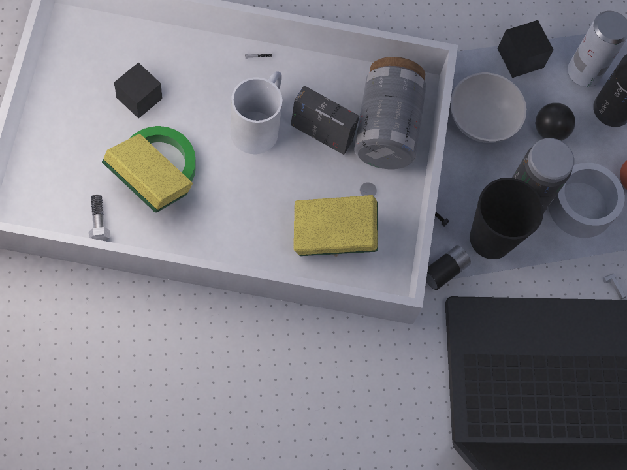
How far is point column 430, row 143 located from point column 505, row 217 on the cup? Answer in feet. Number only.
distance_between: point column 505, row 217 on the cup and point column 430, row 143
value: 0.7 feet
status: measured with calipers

0.7

